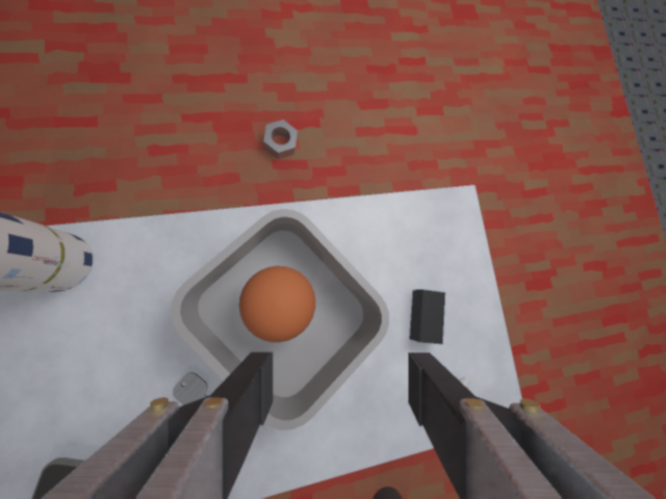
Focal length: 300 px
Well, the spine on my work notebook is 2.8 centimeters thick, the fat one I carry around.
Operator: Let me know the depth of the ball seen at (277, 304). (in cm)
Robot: 23.7 centimeters
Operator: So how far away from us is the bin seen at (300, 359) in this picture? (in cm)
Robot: 29.8 centimeters
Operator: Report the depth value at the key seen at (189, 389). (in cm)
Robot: 27.5 centimeters
